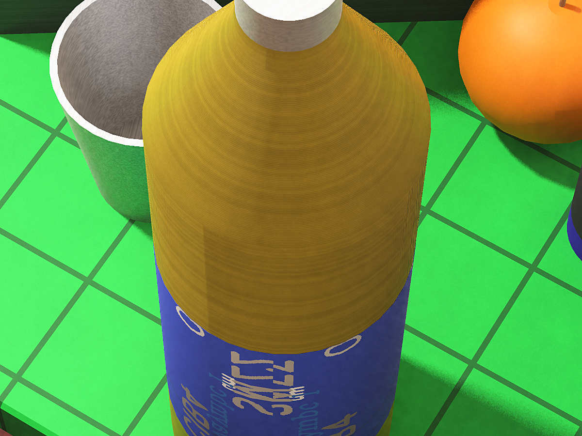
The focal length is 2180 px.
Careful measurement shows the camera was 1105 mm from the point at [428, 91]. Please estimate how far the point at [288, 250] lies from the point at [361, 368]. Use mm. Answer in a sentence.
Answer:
Between the point at [288, 250] and the point at [361, 368], the distance is 130 mm.
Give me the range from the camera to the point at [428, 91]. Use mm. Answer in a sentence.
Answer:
Measured from the camera, the point at [428, 91] is 1105 mm away.
